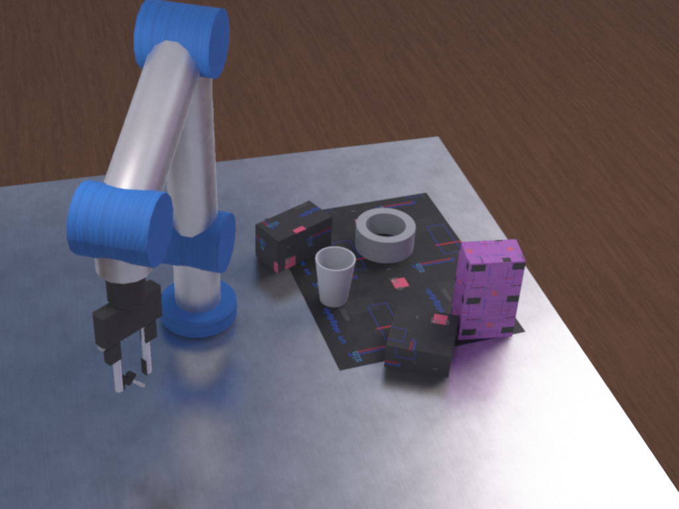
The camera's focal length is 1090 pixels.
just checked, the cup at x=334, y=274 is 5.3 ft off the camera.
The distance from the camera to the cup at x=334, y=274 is 5.3 ft.
